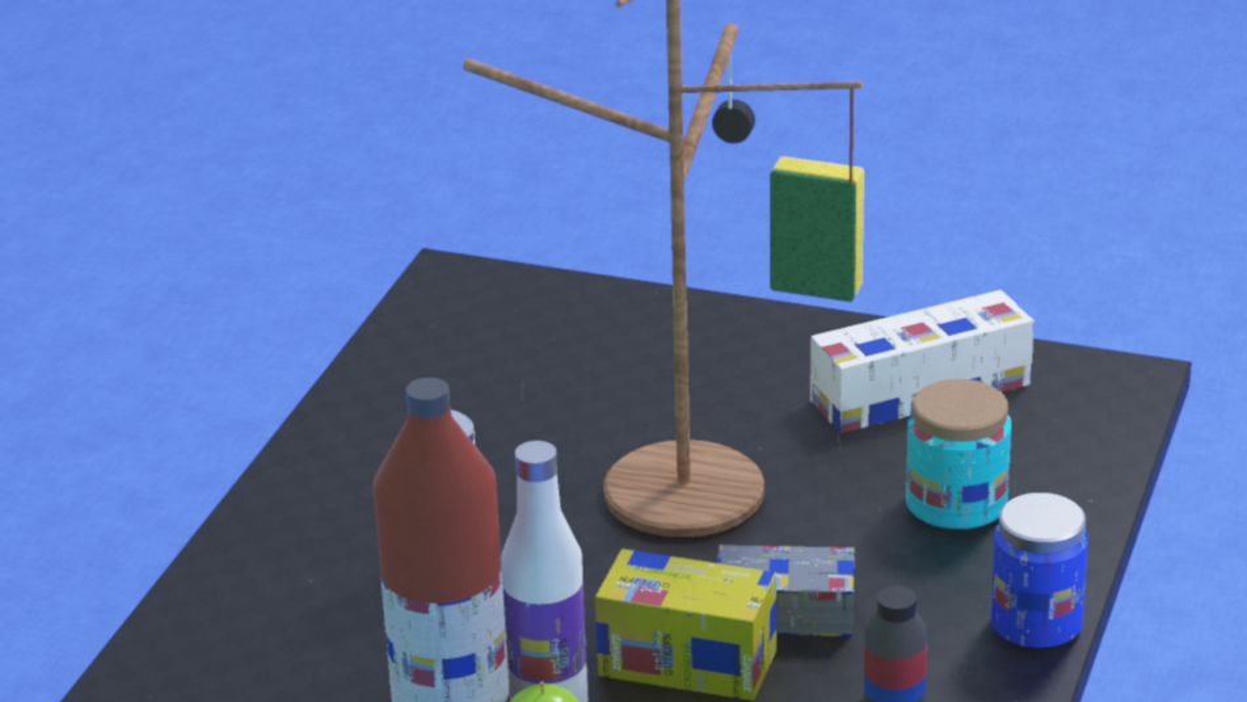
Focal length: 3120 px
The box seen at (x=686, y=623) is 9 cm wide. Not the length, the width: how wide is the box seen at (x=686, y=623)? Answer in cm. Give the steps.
Physical size = 9.0 cm, as given
So the width is 9.0 cm.
